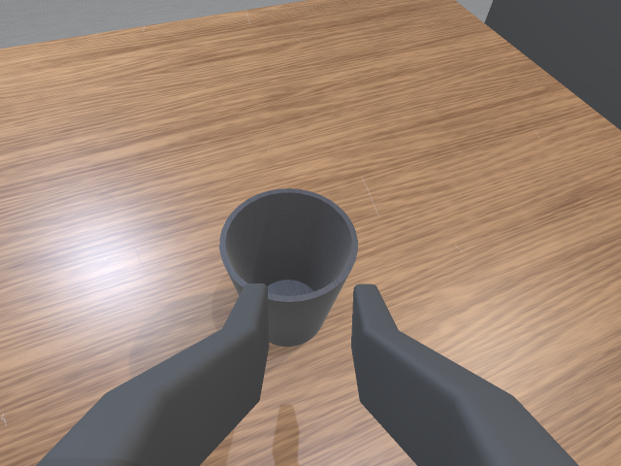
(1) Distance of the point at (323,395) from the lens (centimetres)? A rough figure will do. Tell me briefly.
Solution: The camera sees the point at (323,395) at a depth of 25 cm.
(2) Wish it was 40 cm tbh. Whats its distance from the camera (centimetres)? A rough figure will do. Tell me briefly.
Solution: The distance between the lens and the point at (323,395) is 25 cm.
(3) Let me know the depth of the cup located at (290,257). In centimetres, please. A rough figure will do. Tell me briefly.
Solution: The cup located at (290,257) has a depth from the camera of 27 cm.
